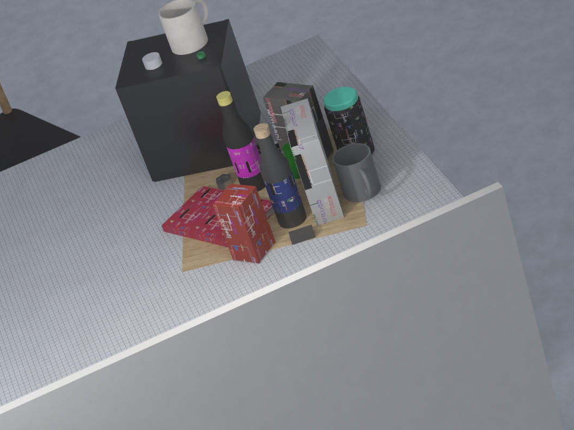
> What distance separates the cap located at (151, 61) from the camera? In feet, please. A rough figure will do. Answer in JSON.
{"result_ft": 11}
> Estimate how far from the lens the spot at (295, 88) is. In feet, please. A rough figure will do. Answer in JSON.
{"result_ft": 11}
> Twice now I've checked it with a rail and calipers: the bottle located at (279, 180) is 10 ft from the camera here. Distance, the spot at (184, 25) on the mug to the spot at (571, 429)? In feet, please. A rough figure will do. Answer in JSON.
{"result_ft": 4}
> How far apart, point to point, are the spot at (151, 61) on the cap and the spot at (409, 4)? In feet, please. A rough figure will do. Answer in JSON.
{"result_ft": 7}
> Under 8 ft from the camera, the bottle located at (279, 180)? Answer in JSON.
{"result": false}
